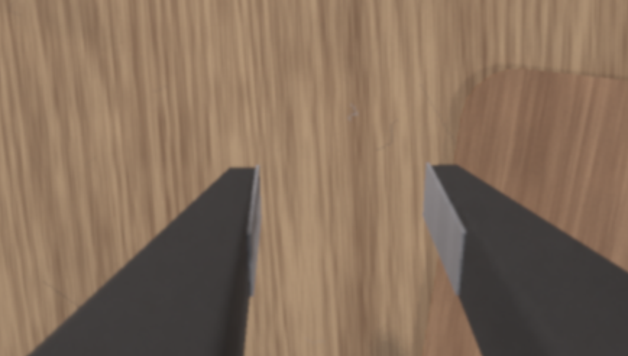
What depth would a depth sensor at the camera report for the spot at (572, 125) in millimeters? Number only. 178
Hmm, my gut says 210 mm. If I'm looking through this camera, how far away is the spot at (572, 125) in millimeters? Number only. 178
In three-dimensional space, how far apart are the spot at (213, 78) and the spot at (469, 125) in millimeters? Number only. 81
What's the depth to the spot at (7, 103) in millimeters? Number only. 198
